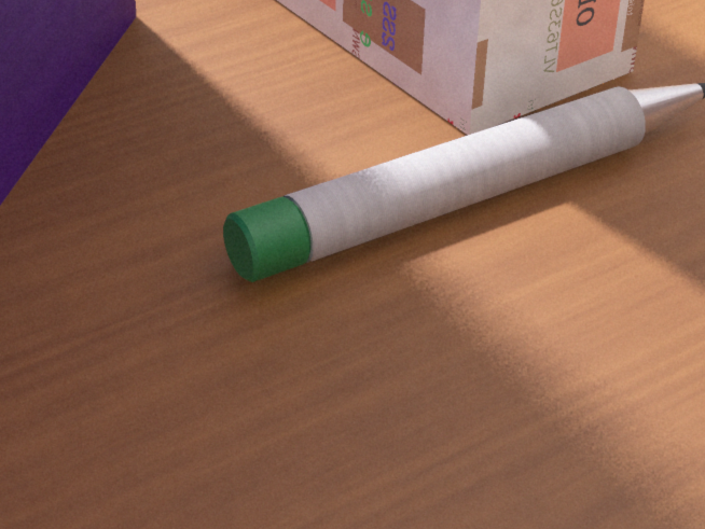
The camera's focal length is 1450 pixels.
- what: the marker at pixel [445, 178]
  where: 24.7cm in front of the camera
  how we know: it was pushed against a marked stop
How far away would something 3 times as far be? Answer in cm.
74.1
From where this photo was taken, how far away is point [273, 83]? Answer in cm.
28.9
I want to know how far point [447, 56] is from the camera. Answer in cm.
27.1
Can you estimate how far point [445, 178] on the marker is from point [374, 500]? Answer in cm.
6.7
